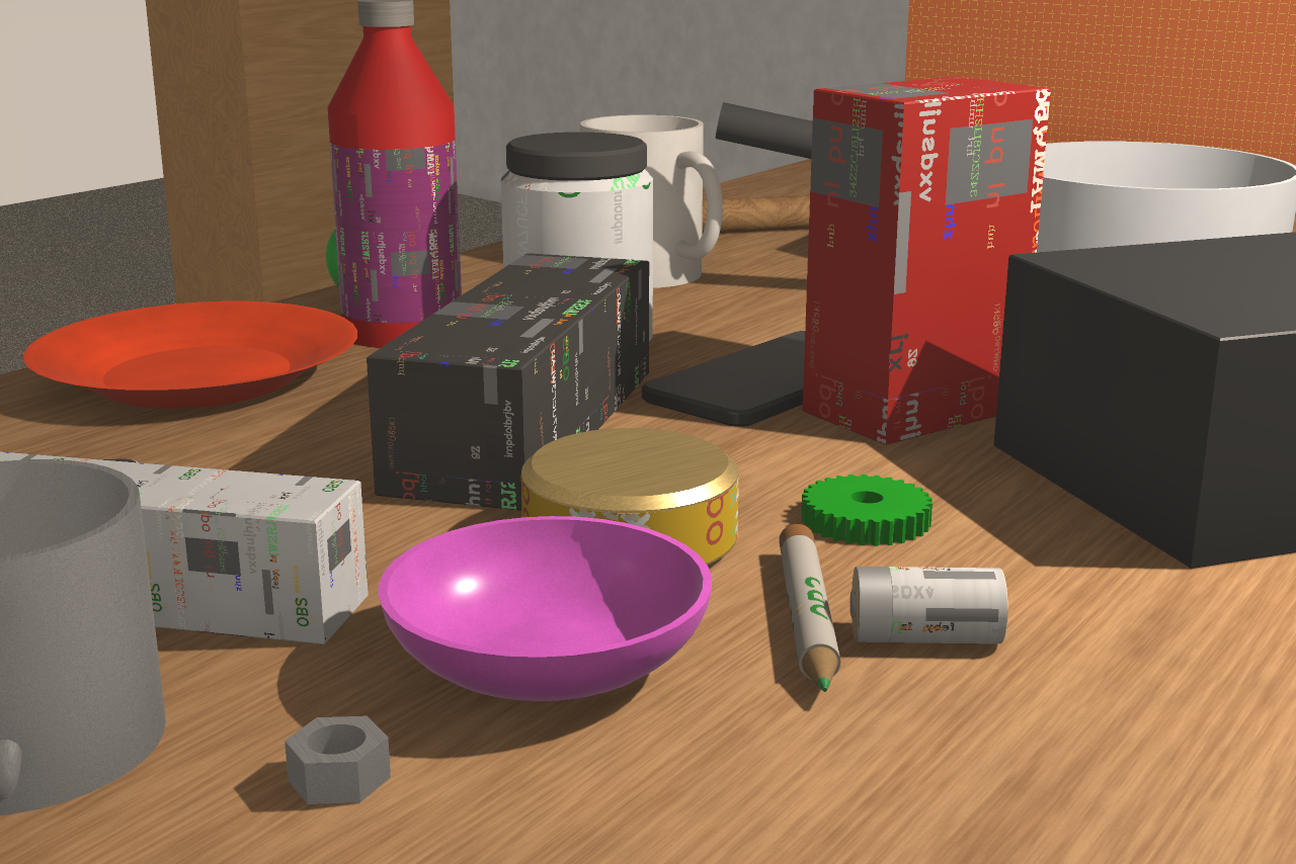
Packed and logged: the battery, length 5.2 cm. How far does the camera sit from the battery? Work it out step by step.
Real size = 5.2 cm, as given
Opposite edges: (849, 604), (1006, 606)
Size in pixels = sqrt((1006 - 849)^2 + (606 - 604)^2) = 157 px
Focal length ≈ 1550 px
Distance from the camera = focal length * real size / size in pixels = 1550 * 5.2 / 157 = 51.3 cm
